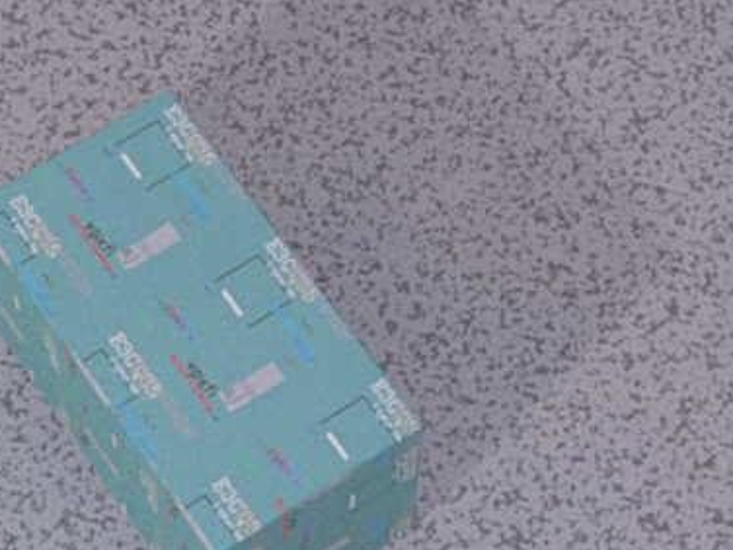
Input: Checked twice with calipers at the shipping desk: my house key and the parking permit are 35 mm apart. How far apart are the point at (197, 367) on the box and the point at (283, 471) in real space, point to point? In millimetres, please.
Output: 39
